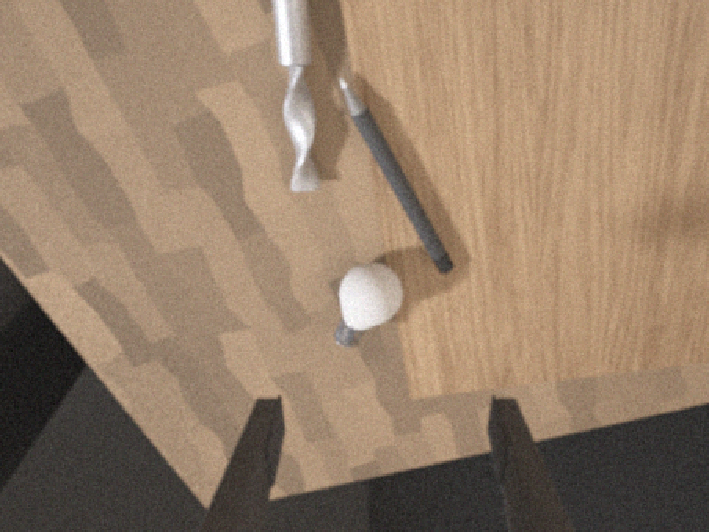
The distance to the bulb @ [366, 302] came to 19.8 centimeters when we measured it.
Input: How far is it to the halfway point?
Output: 9.9 centimeters.
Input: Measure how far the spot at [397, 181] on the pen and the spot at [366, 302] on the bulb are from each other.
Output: 4.7 centimeters.
